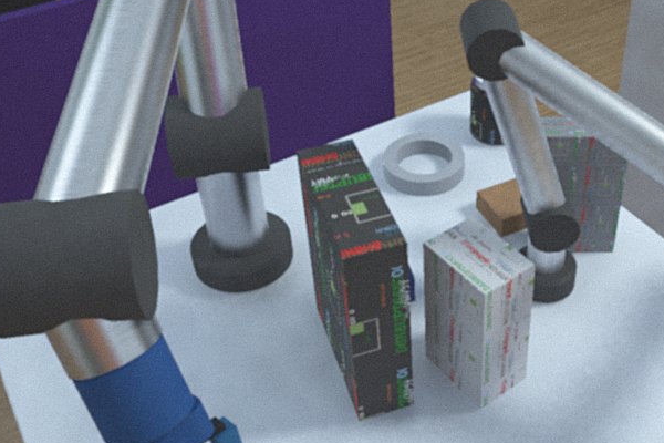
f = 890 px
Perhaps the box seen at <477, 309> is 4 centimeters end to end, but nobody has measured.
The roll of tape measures 11 centimeters across.
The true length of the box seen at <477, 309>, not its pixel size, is 19 centimeters.
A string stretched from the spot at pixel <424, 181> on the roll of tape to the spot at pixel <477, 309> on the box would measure 36 centimeters.
